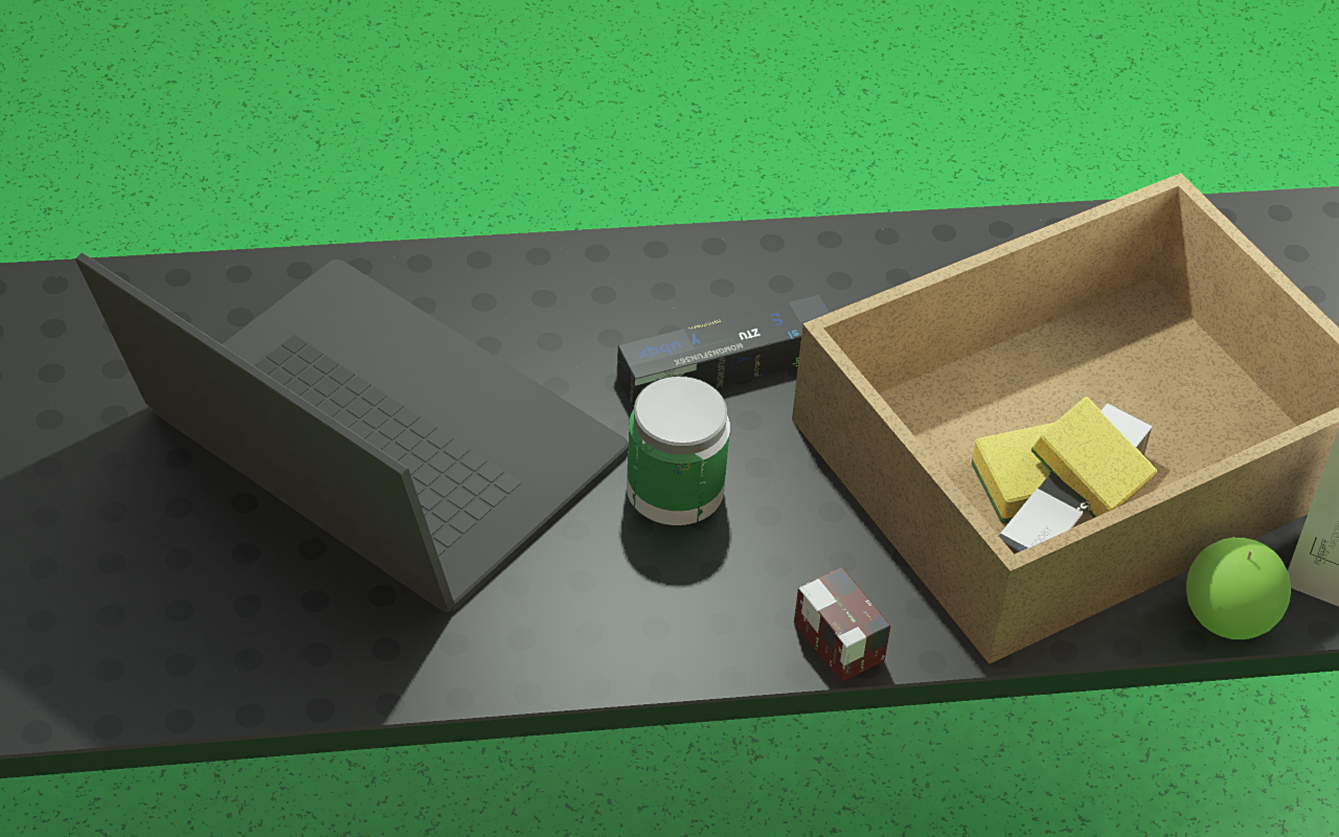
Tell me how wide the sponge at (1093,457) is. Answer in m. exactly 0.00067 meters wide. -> 0.00067 meters can't be right. It looks like about 0.06 meters.
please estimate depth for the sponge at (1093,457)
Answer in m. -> 2.14 meters or so.
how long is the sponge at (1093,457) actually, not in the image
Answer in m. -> Probably 0.09 meters.
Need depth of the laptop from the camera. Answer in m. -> 2.23 meters from the camera.
